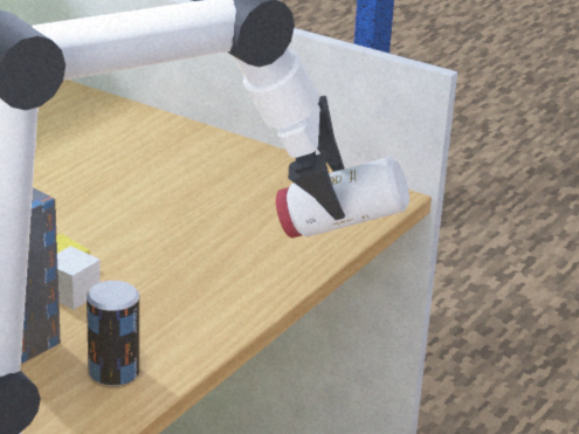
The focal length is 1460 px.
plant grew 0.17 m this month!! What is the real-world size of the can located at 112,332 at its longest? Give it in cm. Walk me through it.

Distance from the camera ≈ 183.2 cm
Opposite edges: (112, 281), (114, 386)
Apparent size = √((114 − 112)² + (386 − 281)²) = 105 px
True size = distance from the camera × apparent size ÷ focal length = 183.2 × 105 ÷ 1460 = 13.2 cm
